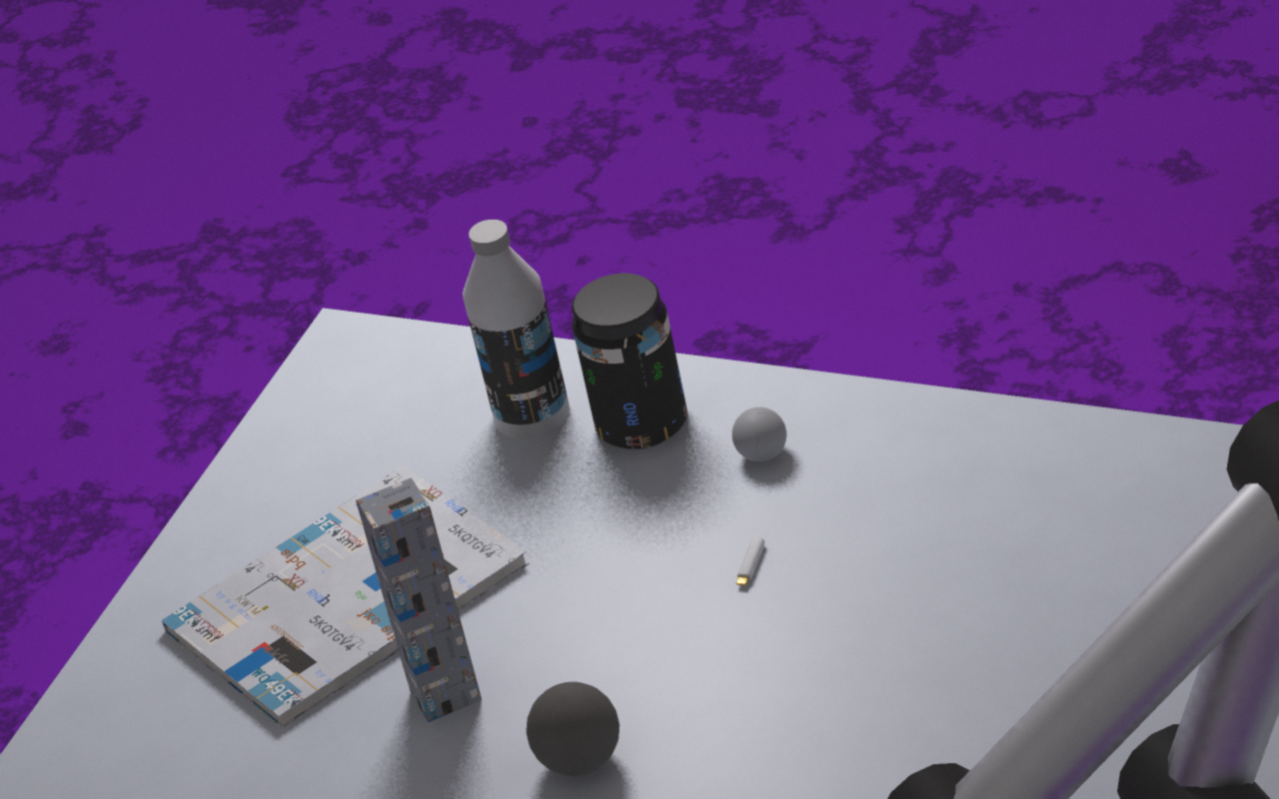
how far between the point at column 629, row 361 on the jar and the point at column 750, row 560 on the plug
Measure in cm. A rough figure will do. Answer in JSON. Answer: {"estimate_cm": 19}
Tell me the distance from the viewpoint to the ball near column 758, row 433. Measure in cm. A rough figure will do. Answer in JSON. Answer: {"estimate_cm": 283}
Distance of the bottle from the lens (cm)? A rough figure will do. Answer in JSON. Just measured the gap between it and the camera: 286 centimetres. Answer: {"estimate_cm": 286}
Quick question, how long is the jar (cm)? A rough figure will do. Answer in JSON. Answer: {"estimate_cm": 14}
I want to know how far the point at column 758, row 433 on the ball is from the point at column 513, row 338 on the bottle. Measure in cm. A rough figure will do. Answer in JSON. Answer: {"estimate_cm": 21}
